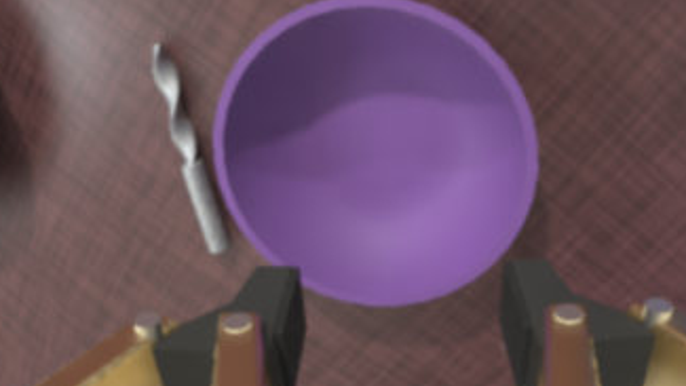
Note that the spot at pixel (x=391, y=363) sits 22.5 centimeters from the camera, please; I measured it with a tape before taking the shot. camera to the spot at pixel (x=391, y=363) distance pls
22.5 centimeters

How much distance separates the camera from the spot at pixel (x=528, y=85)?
17.4 centimeters

